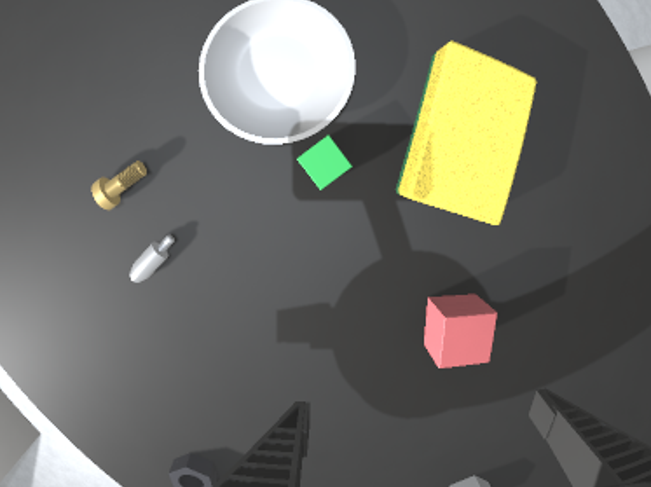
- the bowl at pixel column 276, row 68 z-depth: 0.19 m
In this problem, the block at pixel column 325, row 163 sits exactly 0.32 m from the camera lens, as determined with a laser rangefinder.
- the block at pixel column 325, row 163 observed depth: 0.32 m
